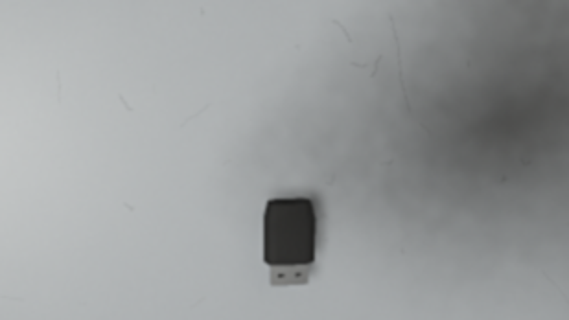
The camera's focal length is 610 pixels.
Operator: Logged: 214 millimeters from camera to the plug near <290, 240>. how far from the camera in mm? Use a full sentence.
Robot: The range from the camera to the plug near <290, 240> is 214 millimeters.
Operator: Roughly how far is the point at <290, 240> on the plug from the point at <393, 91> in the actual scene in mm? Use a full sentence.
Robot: The 3D distance between the point at <290, 240> on the plug and the point at <393, 91> comes to 66 millimeters.
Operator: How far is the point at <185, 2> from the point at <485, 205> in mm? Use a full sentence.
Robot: The distance from the point at <185, 2> to the point at <485, 205> is 139 millimeters.
